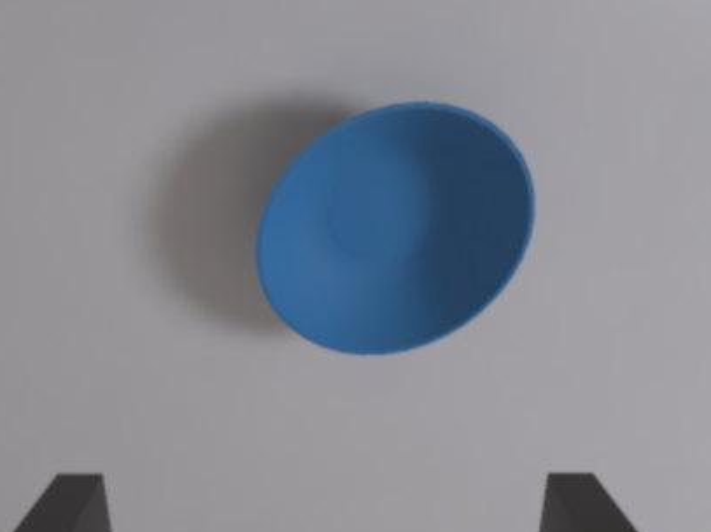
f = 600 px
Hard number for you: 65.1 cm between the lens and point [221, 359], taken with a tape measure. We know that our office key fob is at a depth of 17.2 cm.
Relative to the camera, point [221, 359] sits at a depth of 65.1 cm.
